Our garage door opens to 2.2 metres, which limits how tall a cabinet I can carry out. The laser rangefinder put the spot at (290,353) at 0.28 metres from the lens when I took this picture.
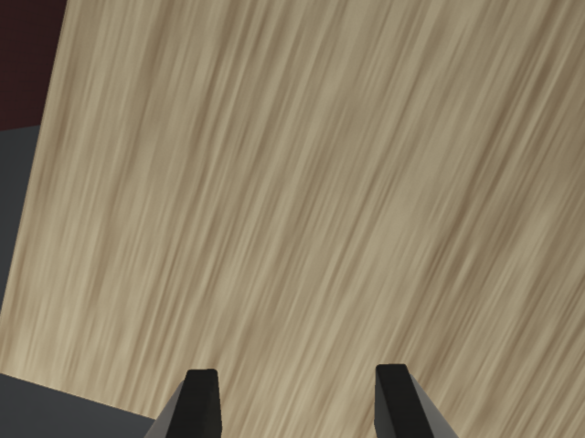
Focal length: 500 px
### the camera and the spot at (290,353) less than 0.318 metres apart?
yep

